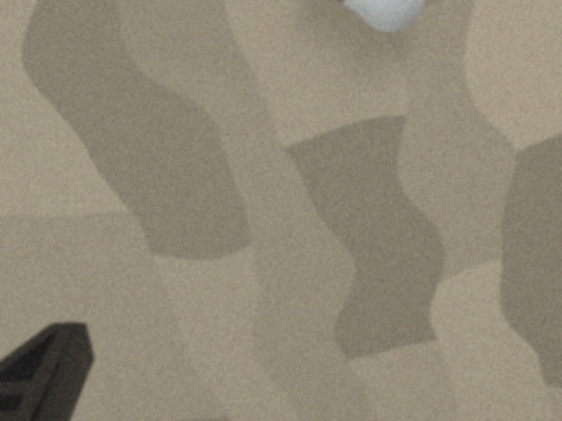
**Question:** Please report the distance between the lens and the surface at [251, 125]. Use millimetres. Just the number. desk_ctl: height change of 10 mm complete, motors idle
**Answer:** 388

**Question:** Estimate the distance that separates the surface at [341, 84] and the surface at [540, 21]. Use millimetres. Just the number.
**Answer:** 95

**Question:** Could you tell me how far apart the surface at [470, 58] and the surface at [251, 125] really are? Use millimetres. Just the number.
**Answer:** 108

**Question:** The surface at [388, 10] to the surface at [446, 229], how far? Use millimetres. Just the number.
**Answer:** 138

